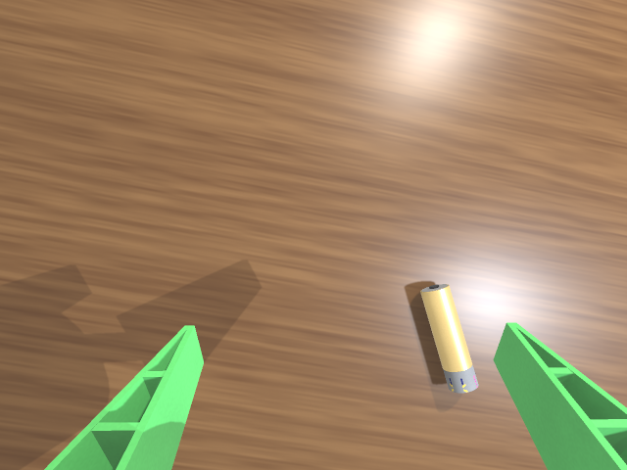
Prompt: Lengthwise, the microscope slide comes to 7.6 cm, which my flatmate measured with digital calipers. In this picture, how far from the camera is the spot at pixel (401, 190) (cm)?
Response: The camera is 23.3 cm from the spot at pixel (401, 190).

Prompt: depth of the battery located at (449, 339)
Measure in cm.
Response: Somewhere near 21.1 cm.

